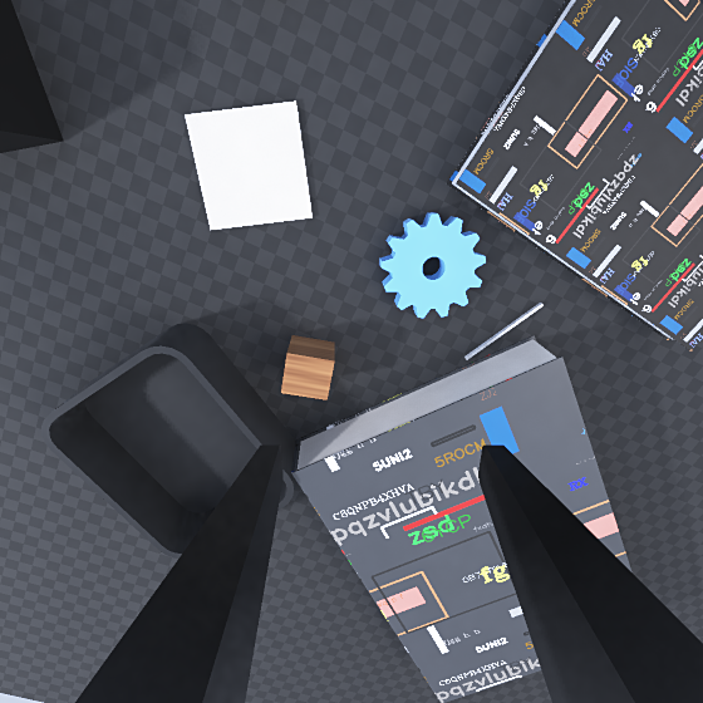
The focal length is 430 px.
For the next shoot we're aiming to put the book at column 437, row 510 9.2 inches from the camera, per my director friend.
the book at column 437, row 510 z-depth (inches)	10.4
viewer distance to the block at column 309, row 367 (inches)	9.2
